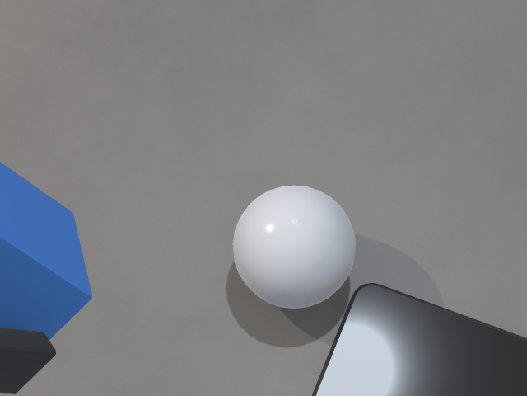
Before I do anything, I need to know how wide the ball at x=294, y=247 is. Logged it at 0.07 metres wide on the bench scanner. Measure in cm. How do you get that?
Actual size = 7.0 cm, as given
So the width is 7.0 cm.
